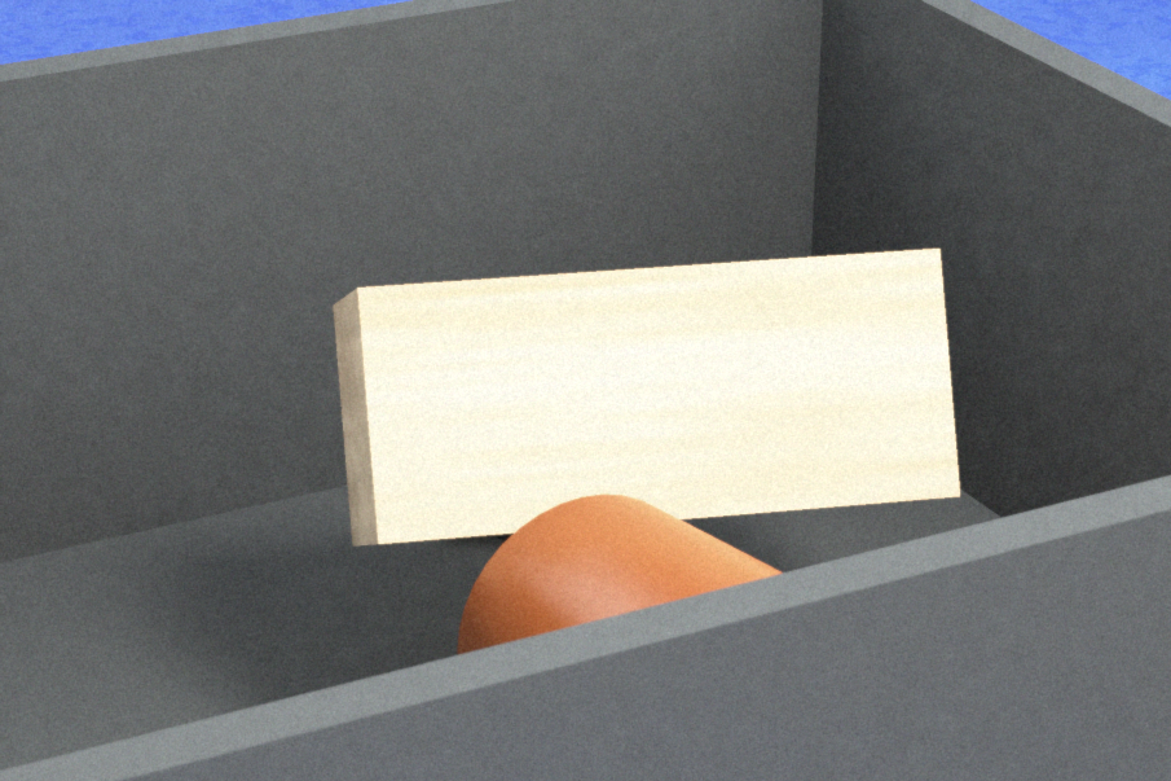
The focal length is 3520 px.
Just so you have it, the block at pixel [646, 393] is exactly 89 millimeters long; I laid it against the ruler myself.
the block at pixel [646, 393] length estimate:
89 millimeters
